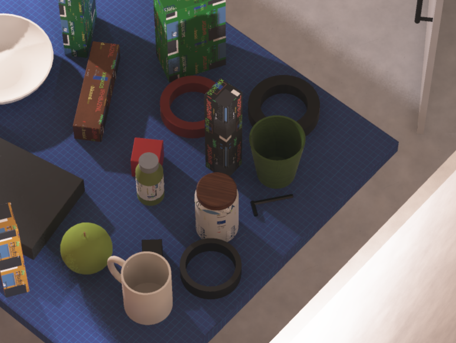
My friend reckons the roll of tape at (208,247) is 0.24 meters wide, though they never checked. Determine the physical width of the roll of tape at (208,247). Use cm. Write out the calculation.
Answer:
Distance from the camera ≈ 286.5 cm
Opposite edges: (179, 268), (241, 268)
Apparent size = 241 - 179 = 62 px
Focal length ≈ 1900 px
True size = distance from the camera · apparent size / focal length = 286.5 · 62 / 1900 = 9.3 cm
